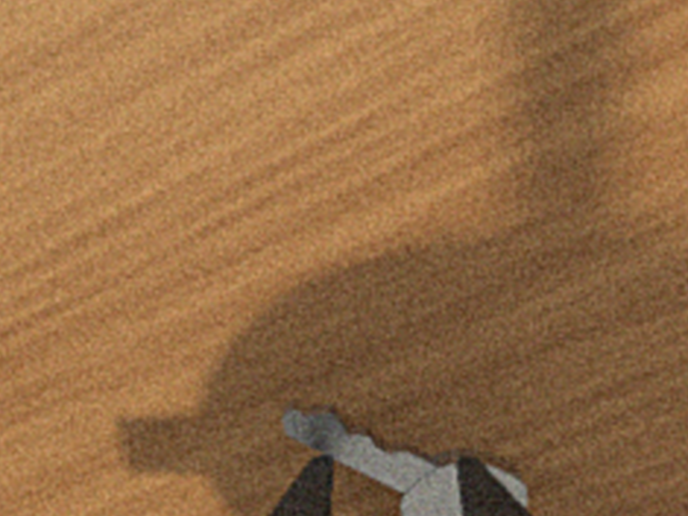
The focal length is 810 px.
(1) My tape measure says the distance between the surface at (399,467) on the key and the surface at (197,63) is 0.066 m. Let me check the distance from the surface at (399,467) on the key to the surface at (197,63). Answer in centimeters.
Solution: According to the information above, 6.6 centimeters.
